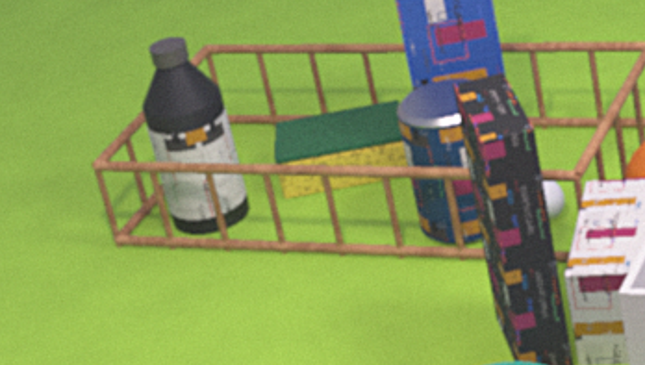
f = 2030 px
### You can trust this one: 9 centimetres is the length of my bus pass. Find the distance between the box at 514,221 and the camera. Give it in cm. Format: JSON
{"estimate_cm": 131}

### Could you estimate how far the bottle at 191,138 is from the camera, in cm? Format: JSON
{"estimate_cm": 161}

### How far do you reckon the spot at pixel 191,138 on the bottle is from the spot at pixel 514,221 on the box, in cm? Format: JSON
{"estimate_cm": 38}

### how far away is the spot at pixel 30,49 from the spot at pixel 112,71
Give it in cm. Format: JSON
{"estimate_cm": 13}

